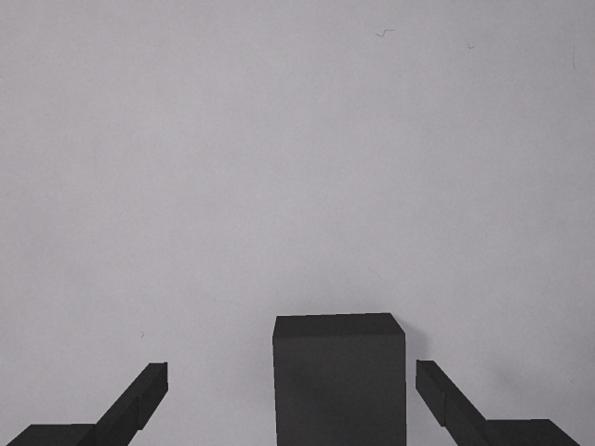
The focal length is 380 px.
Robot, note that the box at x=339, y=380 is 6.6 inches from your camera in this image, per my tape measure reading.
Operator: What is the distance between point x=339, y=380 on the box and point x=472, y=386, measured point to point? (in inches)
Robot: 3.2 inches.
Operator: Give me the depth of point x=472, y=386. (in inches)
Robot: 7.8 inches.
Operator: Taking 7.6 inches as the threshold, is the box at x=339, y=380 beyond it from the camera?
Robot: No.
